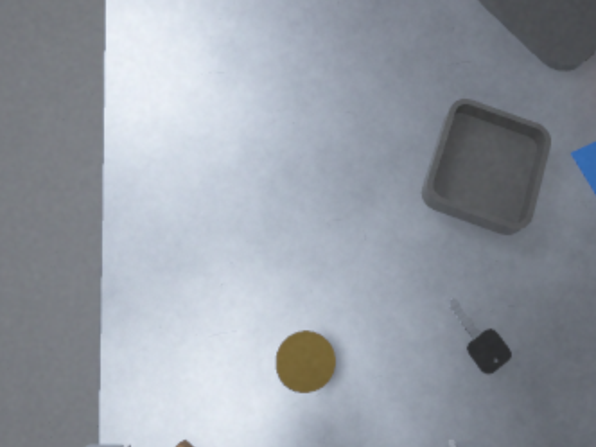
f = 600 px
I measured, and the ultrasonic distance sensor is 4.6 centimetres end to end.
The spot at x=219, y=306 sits 46 centimetres from the camera.
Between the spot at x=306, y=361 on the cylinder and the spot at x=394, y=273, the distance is 11 centimetres.
